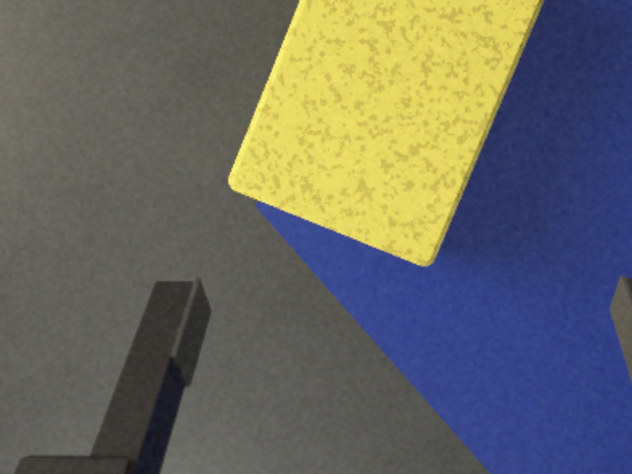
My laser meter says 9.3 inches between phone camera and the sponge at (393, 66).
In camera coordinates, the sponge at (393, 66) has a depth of 9.3 inches.
